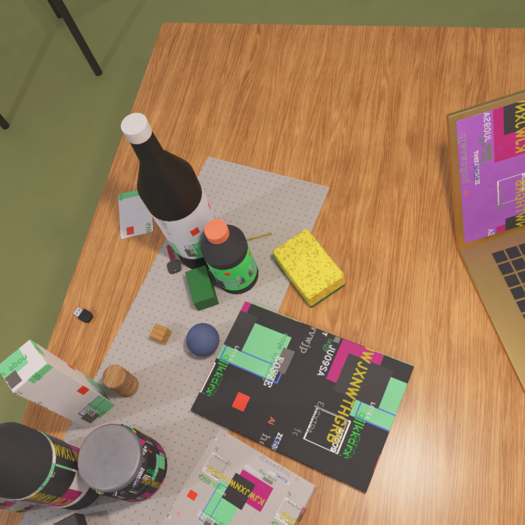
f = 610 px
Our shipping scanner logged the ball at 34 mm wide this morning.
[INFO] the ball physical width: 34 mm.
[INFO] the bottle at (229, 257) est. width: 45 mm.
